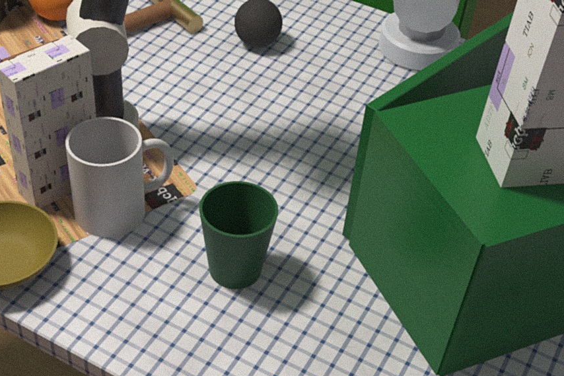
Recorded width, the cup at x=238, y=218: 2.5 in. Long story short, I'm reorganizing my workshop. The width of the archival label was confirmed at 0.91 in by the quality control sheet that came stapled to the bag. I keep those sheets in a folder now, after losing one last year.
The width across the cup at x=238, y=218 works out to 2.5 in.
